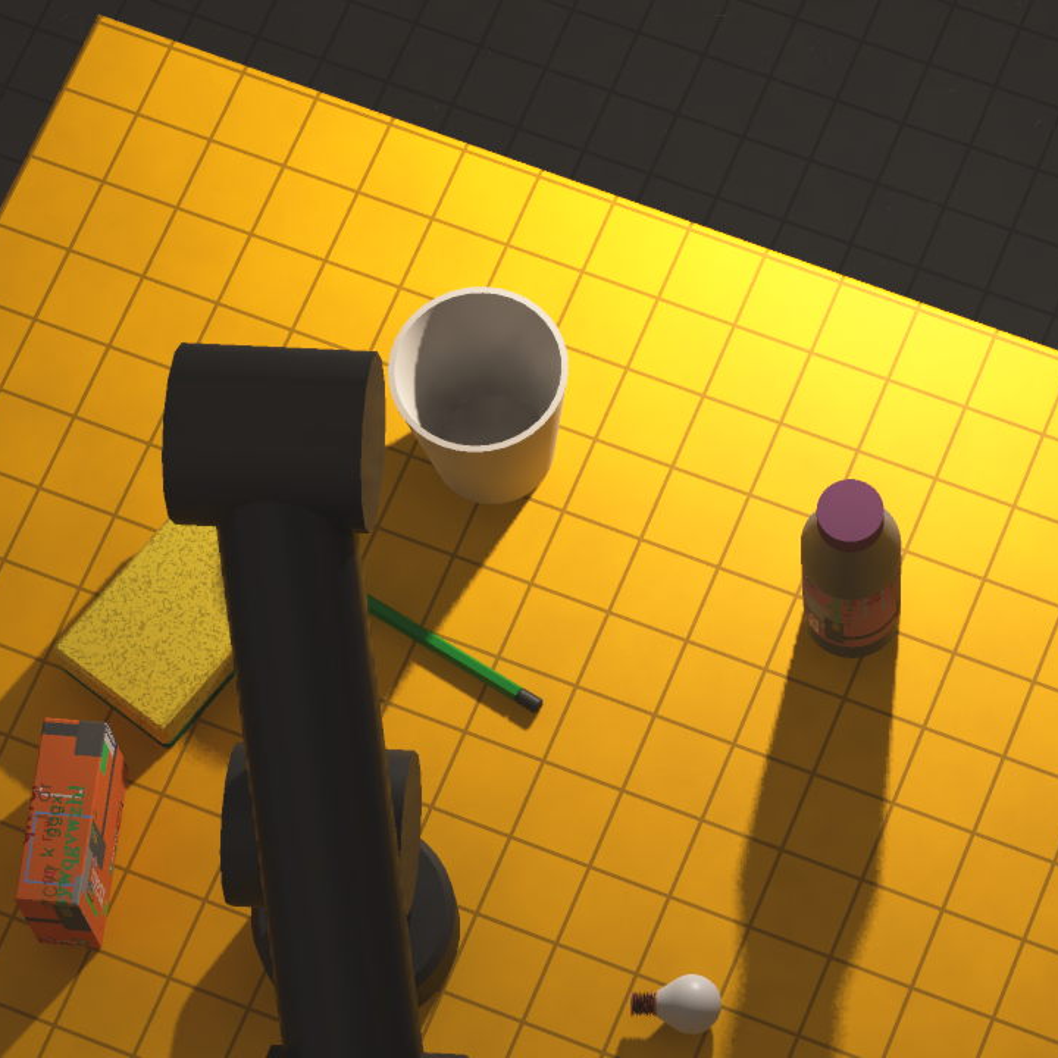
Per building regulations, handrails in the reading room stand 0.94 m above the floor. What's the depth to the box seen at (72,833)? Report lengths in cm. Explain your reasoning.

True size ≈ 10.3 cm
Edges: (55, 943), (88, 722)
Apparent size = sqrt((88 - 55)^2 + (943 - 722)^2) = 223 px
Focal length ≈ 4620 px
Distance = focal length * true size / apparent size = 4620 * 10.3 / 223 = 213.4 cm
